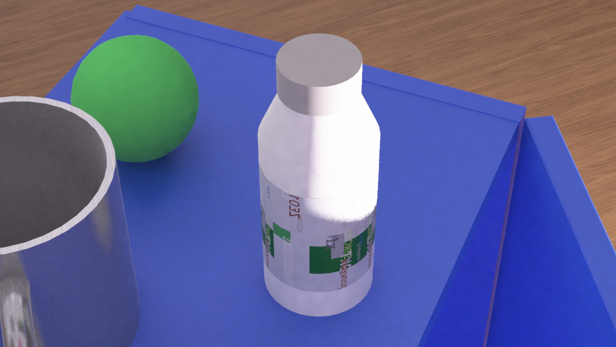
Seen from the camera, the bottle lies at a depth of 40 centimetres.
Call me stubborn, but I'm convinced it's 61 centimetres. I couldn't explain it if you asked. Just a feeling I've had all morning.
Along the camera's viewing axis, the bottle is 40 centimetres out.
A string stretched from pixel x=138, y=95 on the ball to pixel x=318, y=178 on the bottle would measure 11 centimetres.
